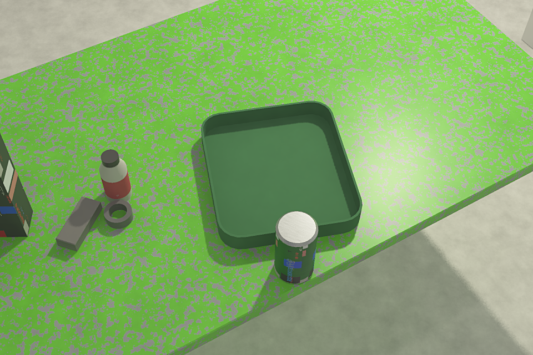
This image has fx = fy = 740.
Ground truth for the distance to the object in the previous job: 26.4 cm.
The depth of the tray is 135.4 cm.
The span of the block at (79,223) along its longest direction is 9.7 cm.
